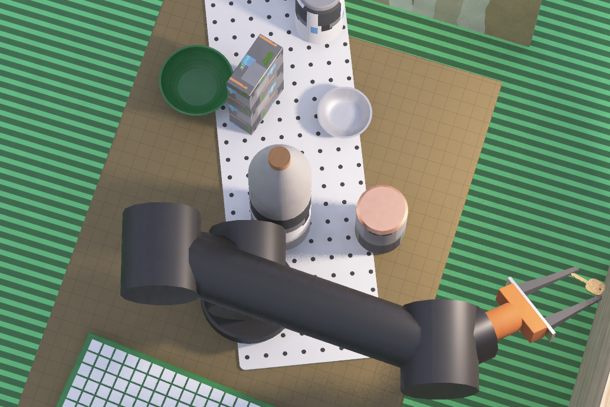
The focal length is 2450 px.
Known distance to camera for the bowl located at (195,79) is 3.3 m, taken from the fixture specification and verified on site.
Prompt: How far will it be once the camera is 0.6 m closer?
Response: 2.7 m

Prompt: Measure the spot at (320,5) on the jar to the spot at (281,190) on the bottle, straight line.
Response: 0.3 m

